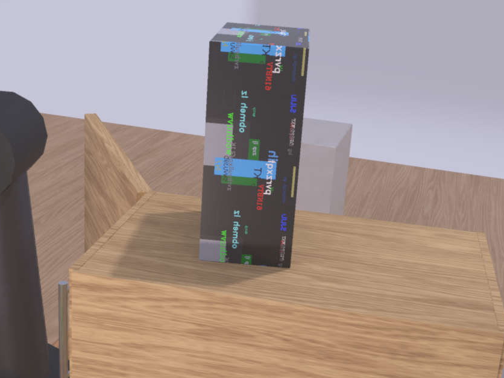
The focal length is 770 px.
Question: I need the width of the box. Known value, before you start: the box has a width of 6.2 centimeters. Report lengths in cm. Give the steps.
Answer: Physical span = 6.2 cm (from the question)
Answer: 6.2 cm
